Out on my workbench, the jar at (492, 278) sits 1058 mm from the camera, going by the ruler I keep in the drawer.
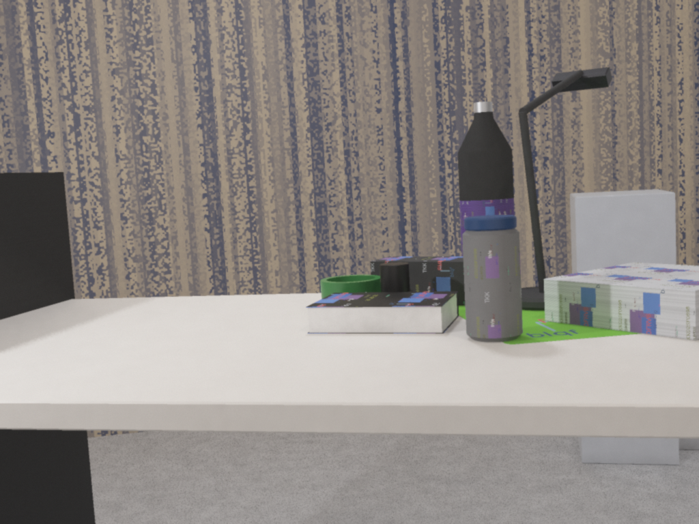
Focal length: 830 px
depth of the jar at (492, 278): 1058 mm
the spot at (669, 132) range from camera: 4173 mm
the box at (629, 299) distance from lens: 1084 mm
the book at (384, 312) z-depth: 1172 mm
